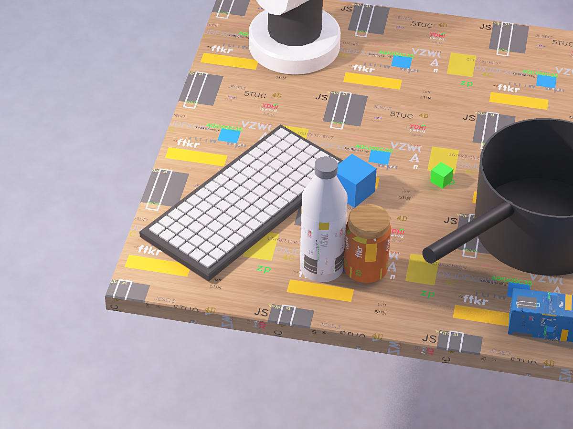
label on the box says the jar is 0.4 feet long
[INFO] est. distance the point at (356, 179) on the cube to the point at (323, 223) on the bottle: 0.6 feet.
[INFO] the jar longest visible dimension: 0.4 feet.
